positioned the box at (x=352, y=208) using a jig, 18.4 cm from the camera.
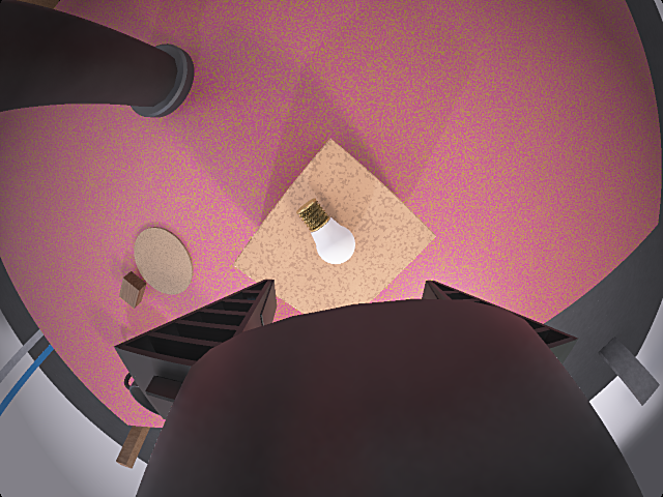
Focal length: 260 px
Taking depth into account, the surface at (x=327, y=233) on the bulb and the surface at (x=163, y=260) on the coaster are 26 cm apart.
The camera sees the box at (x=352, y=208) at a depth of 18.4 cm.
